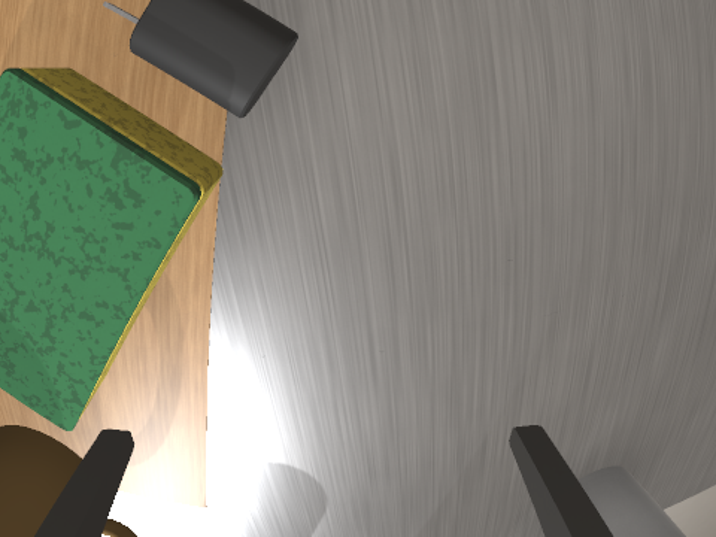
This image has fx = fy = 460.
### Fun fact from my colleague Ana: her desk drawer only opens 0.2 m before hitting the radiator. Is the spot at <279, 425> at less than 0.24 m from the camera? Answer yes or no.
yes

